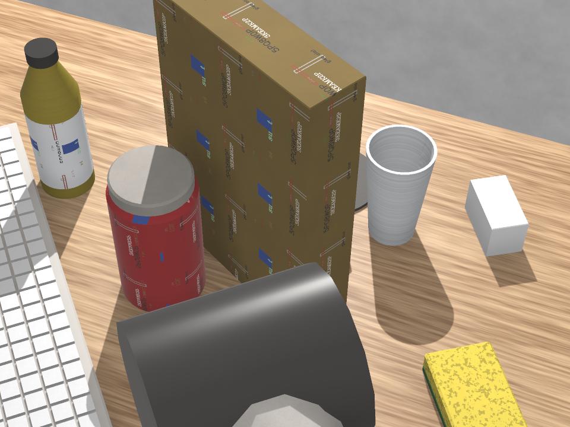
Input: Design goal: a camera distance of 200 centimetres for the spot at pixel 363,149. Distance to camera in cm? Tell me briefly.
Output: 114 centimetres, roughly.
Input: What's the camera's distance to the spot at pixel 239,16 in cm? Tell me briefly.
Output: About 82.4 centimetres.
